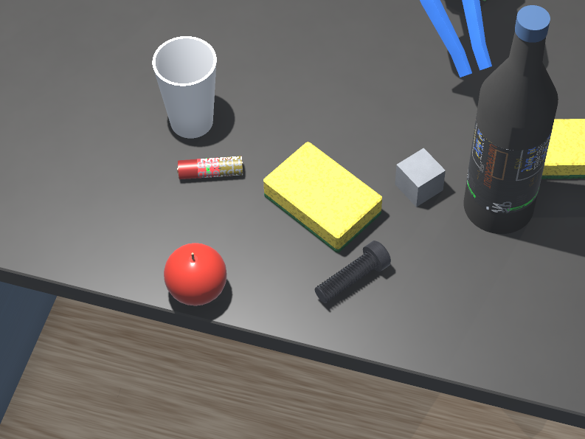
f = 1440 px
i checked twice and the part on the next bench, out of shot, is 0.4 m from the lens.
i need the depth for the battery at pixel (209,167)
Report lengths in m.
1.56 m

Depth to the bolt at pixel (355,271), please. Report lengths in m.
1.48 m

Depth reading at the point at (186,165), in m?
1.56 m

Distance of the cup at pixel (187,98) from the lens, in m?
1.53 m

